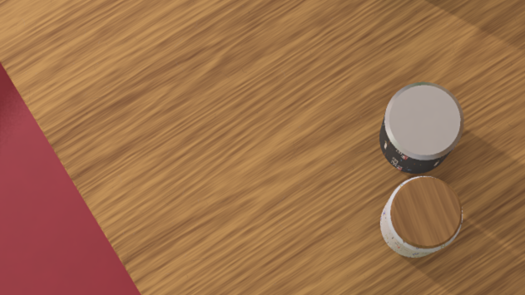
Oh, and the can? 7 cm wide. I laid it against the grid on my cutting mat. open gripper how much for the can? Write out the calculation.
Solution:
Physical size ≈ 7.0 cm (your figure)
No estimate is needed, so the answer is 7.0 cm.
